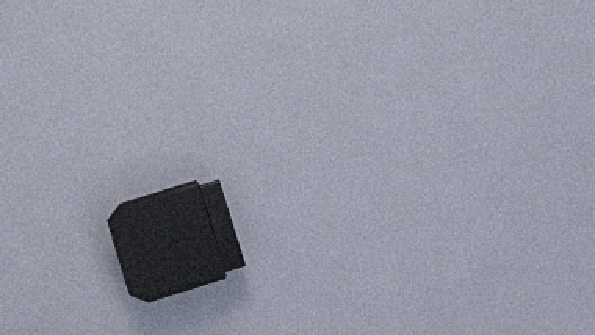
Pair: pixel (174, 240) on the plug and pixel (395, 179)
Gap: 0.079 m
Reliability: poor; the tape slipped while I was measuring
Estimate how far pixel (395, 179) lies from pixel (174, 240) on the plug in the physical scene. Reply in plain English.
Just about 0.088 m.
